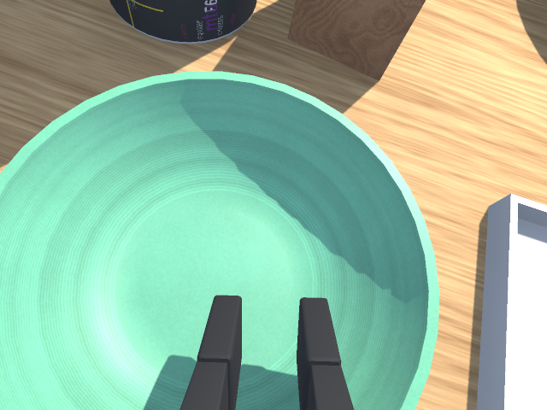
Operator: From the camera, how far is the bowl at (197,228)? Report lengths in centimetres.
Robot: Roughly 12.7 cm.
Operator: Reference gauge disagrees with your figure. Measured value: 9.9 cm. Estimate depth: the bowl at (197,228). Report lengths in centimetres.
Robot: 9.9 cm.
